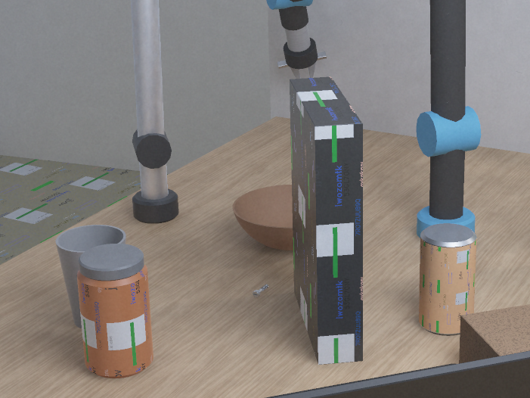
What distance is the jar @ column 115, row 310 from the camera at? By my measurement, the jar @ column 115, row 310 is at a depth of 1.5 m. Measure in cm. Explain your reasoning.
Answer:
Depth ≈ 150.0 cm (given)
So the depth is 150.0 cm.
